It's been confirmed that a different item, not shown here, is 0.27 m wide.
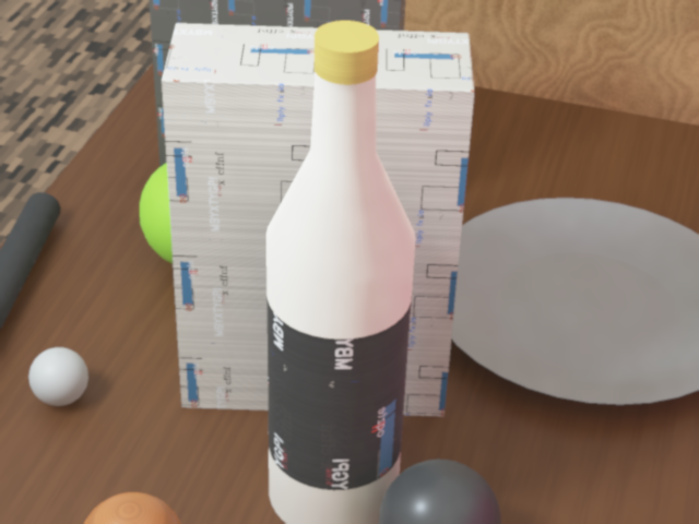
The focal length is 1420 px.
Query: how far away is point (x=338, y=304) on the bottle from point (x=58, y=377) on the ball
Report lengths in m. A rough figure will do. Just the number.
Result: 0.24
